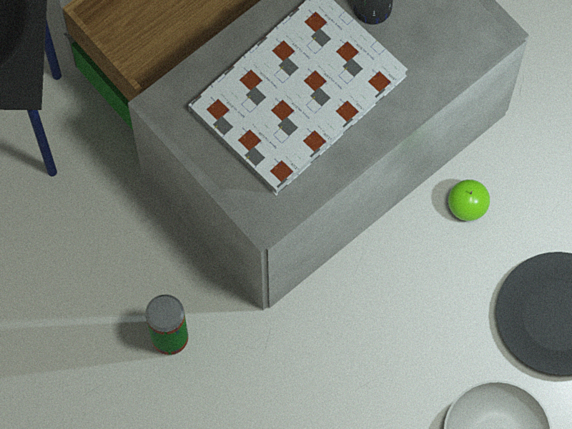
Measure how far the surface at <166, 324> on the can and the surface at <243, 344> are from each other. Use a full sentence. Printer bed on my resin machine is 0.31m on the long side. The 3D distance between the surface at <166, 324> on the can and the surface at <243, 344> comes to 0.17m.
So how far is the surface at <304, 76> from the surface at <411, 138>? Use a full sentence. The Euclidean distance from the surface at <304, 76> to the surface at <411, 138> measures 0.17m.
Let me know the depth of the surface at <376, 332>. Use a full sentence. The surface at <376, 332> is at a depth of 2.87m.
